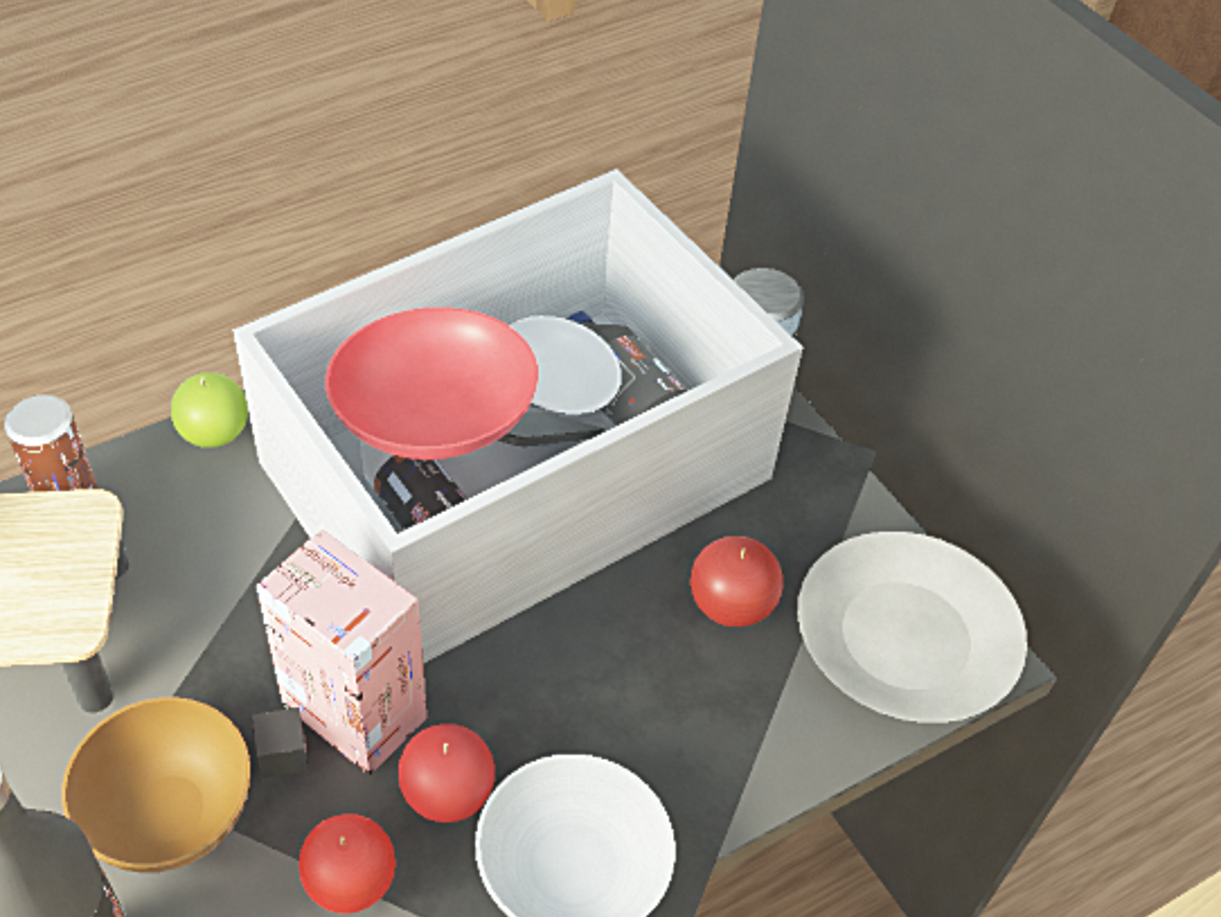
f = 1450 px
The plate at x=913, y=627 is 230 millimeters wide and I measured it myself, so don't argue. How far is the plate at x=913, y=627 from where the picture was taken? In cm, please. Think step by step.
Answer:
Actual span = 23.0 cm (as stated)
Edges: (808, 574), (1017, 679)
Span in pixels = sqrt((1017 - 808)^2 + (679 - 574)^2) = 234 px
Depth = focal length * actual span / span in pixels = 1450 * 23.0 / 234 = 142.5 cm
